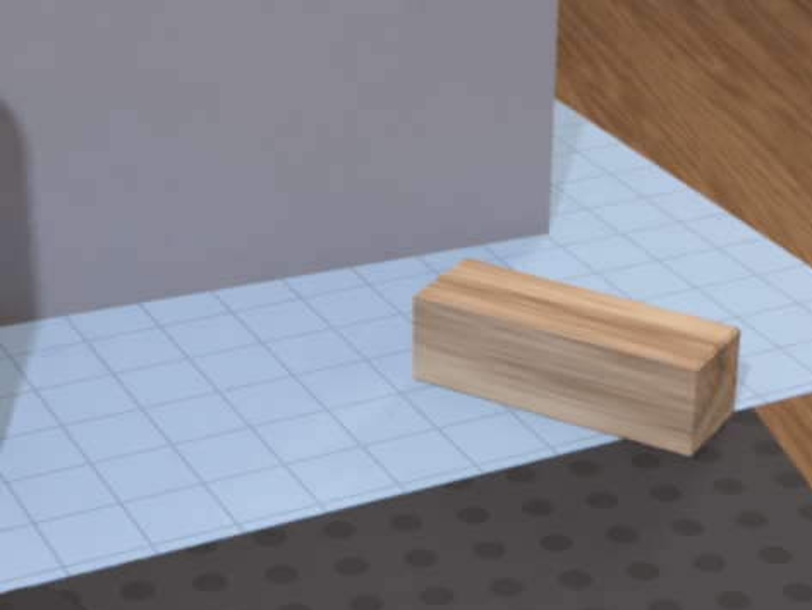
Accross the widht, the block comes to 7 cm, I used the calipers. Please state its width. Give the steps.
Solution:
Physical size = 7.0 cm (as stated)
Answer: 7.0 cm
